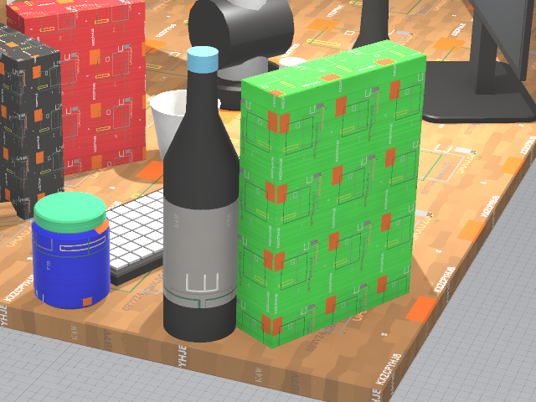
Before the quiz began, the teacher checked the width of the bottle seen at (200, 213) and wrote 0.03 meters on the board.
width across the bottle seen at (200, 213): 0.03 meters
